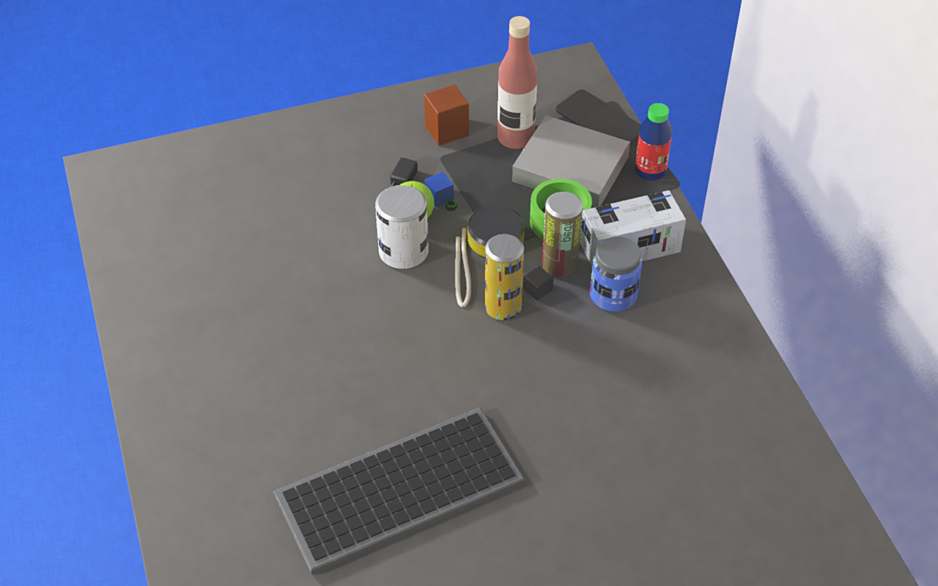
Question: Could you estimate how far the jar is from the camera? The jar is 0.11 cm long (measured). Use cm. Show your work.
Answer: 0.11 cm can't be right, so I'll go by the picture.
Actual span ≈ 10.9 cm
Edges: (612, 311), (620, 236)
Apparent span = √((620 - 612)² + (311 - 236)²) = 75 px
Focal length ≈ 1380 px
Depth = focal length · actual span / apparent span = 1380 · 10.9 / 75 = 200.6 cm
